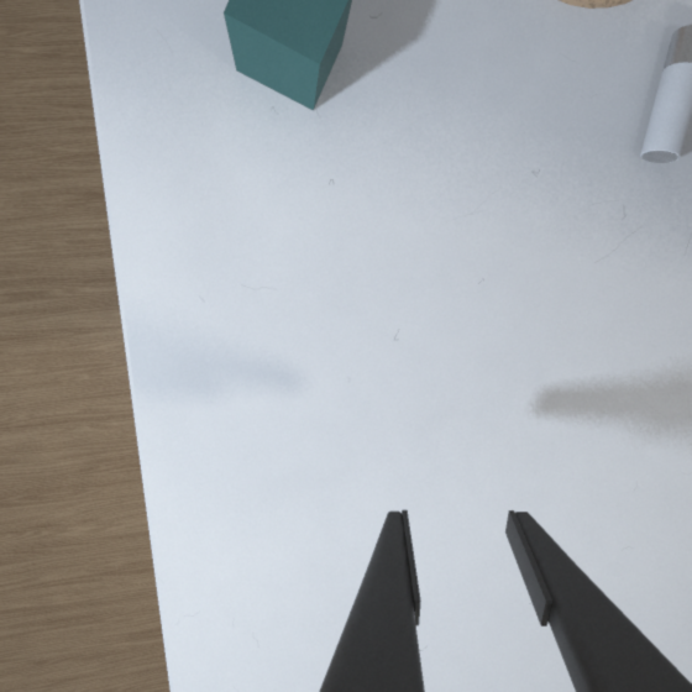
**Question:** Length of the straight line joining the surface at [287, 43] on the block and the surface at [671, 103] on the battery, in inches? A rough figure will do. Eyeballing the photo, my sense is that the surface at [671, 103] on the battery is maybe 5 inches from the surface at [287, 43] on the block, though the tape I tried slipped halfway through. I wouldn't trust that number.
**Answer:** 6

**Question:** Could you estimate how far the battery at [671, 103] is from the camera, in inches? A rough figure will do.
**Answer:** 8

